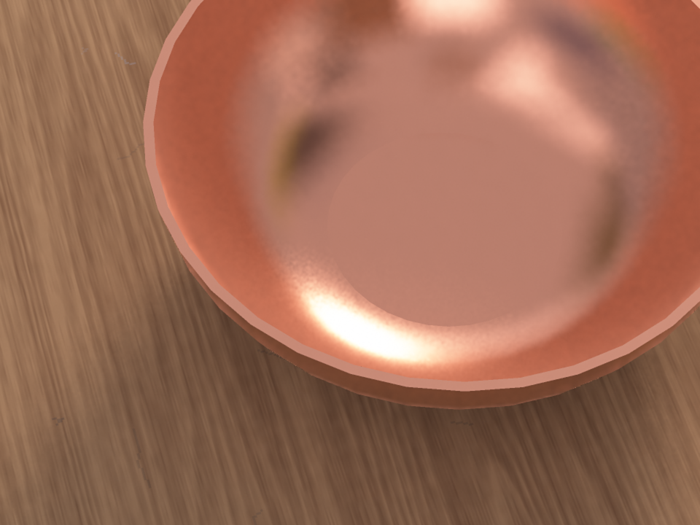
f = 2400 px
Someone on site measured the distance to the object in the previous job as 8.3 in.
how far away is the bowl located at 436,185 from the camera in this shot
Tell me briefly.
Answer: The bowl located at 436,185 sits about 29.4 in away.
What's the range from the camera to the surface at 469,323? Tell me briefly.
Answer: 28.3 in, roughly.
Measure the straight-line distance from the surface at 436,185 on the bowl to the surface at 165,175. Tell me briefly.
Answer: The distance is about 3.7 in.
